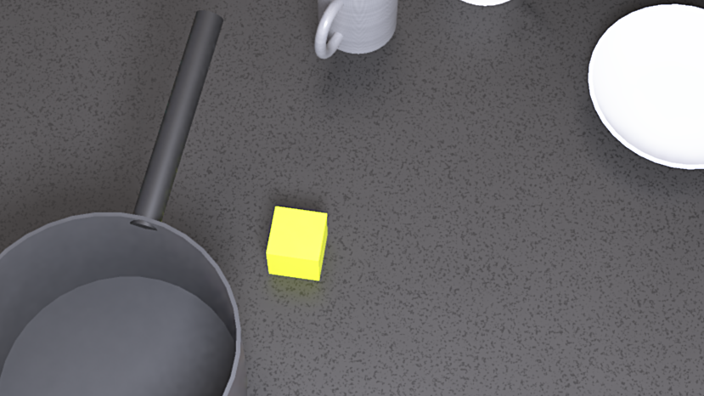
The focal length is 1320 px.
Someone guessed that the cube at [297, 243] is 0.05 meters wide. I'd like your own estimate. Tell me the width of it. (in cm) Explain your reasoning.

Distance: about 103.5 cm
Edge pixels: (269, 239), (325, 247)
Size in pixels = sqrt((325 - 269)^2 + (247 - 239)^2) = 57 px
Physical size = distance * size in pixels / focal length = 103.5 * 57 / 1320 = 4.5 cm
